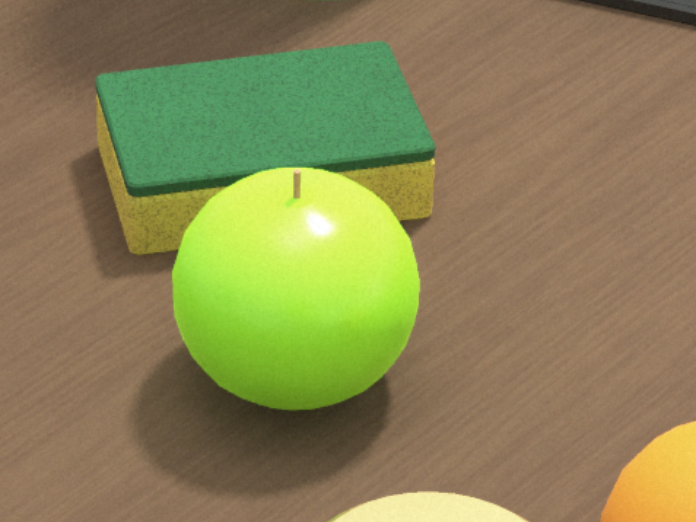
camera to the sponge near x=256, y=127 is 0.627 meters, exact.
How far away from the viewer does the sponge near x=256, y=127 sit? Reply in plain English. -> 0.627 meters.
